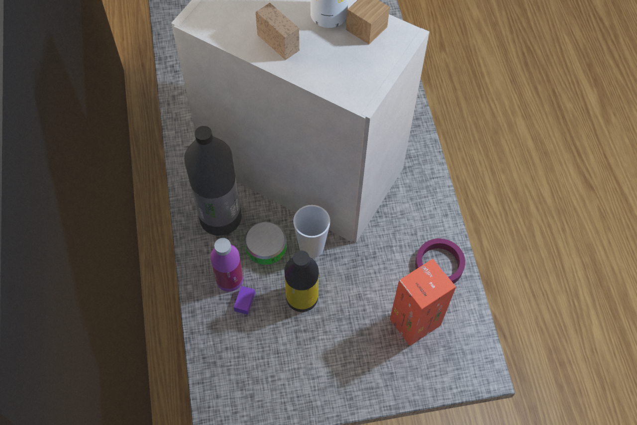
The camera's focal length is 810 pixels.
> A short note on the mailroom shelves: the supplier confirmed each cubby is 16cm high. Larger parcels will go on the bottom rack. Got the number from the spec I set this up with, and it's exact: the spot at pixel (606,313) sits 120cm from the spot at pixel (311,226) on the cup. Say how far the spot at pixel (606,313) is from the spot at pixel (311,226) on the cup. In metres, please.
1.2
